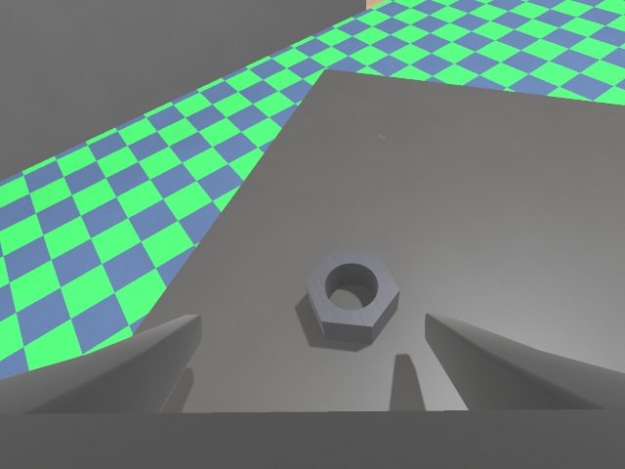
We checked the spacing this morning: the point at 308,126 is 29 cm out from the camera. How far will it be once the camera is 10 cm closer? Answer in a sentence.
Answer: Going by the figure you gave, it's 19 cm.
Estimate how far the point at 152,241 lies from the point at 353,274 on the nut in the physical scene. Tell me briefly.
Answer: Straight line: 12.9 cm.
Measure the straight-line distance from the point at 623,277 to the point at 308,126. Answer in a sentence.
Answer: I get 21.3 cm.
